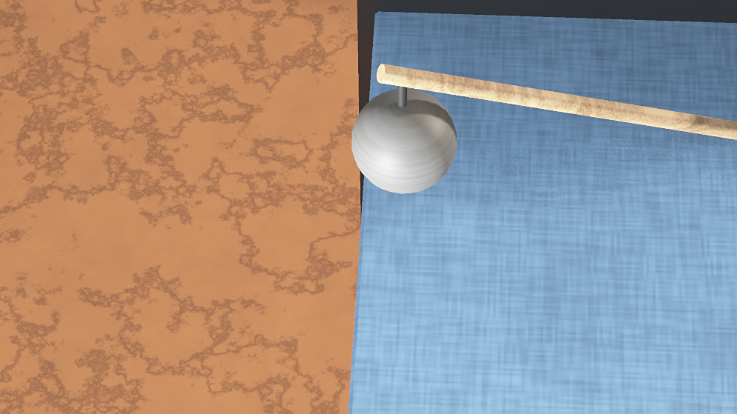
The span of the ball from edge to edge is 3.9 cm.
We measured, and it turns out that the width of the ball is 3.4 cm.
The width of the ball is 3.4 cm.
